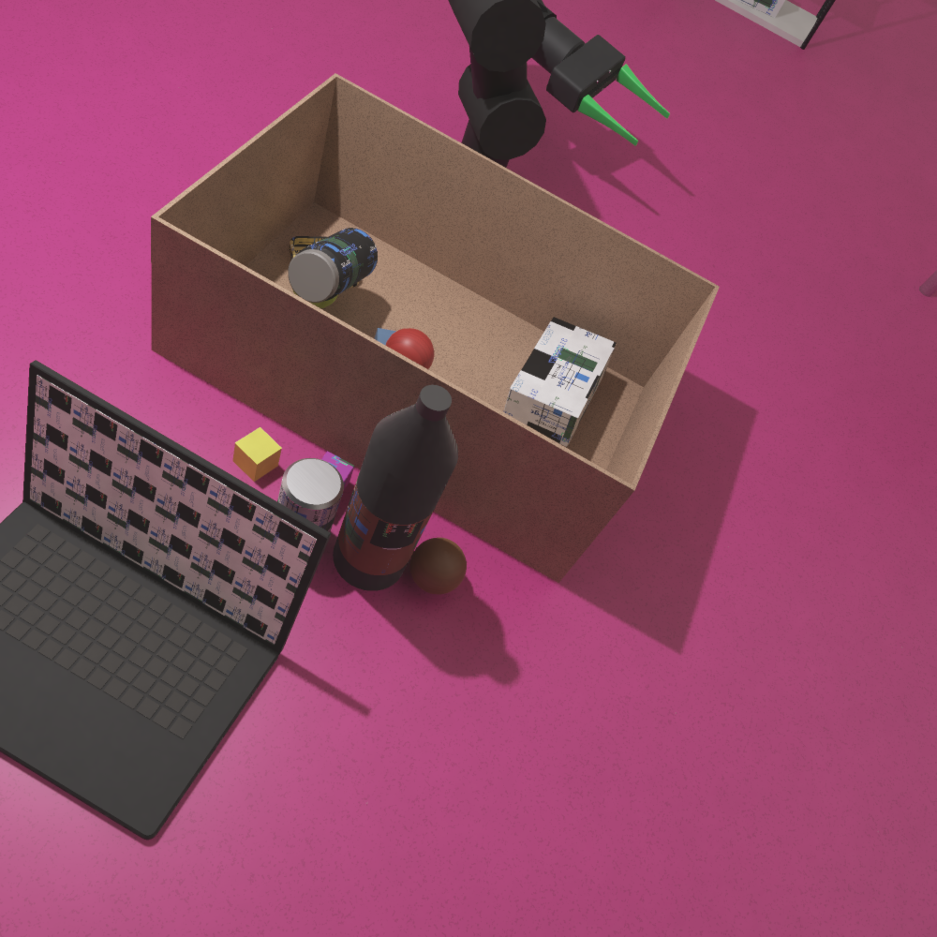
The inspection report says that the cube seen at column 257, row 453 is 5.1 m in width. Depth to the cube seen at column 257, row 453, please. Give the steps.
5.1 m can't be right, so I'll go by the picture.
Physical span ≈ 5.1 cm
Edges: (241, 439), (272, 469)
Apparent span = sqrt((272 - 241)^2 + (469 - 439)^2) = 43 px
Focal length ≈ 860 px
Distance from the camera = focal length * physical span / apparent span = 860 * 5.1 / 43 = 102.0 cm
